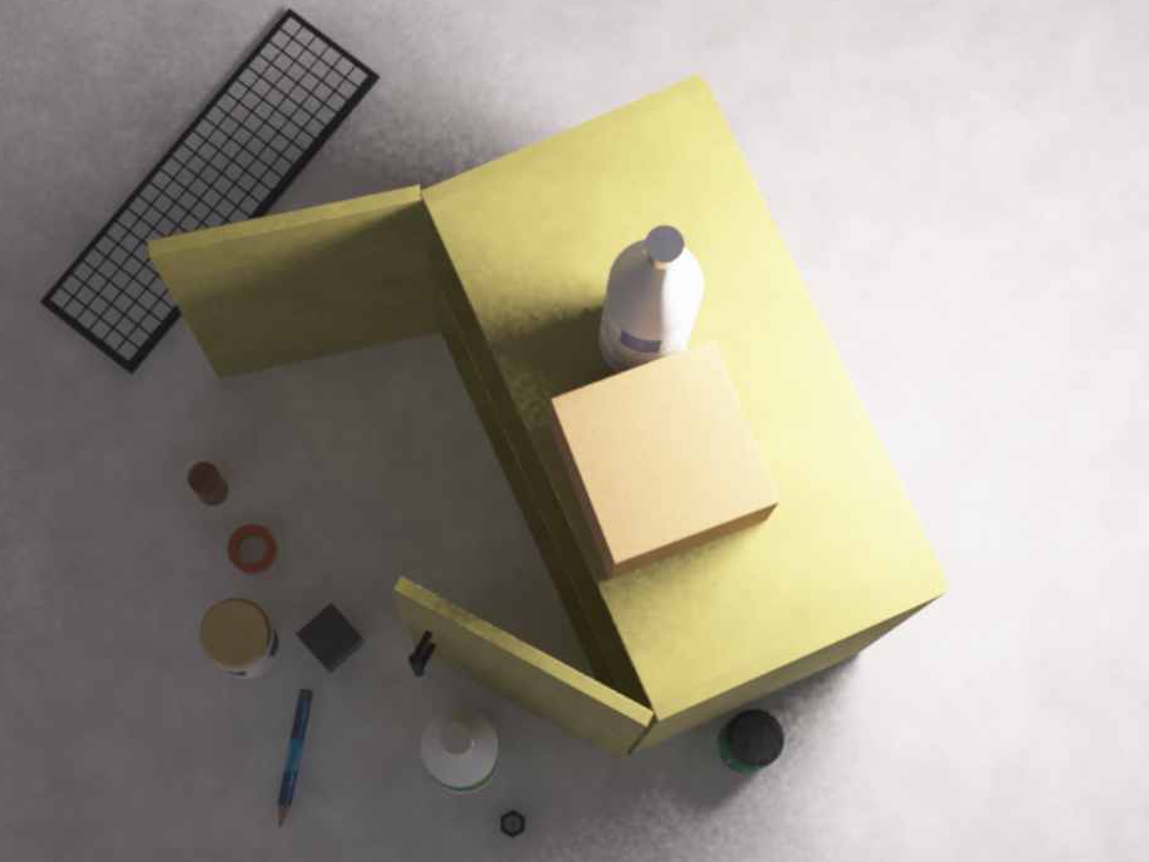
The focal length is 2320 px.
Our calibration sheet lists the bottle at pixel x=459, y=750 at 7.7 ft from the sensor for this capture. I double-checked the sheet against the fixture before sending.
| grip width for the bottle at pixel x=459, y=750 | 0.3 ft. |
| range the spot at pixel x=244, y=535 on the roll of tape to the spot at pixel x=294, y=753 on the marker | 0.8 ft. |
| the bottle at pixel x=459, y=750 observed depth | 7.7 ft. |
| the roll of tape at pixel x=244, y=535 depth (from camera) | 8.9 ft. |
